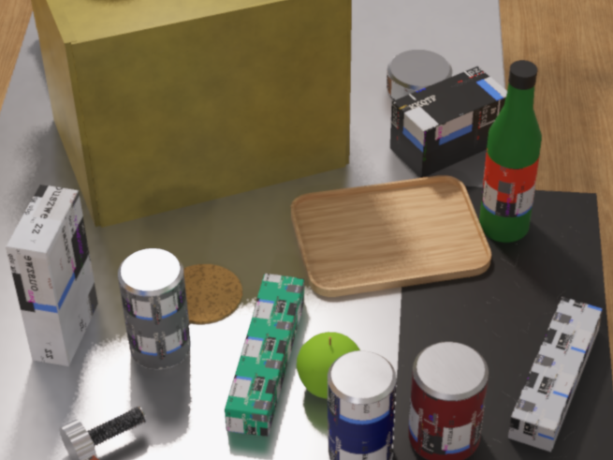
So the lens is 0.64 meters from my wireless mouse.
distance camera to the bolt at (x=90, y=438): 1.4 meters
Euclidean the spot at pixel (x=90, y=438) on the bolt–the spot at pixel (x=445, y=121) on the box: 0.6 meters
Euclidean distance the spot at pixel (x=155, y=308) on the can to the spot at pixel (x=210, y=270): 0.2 meters
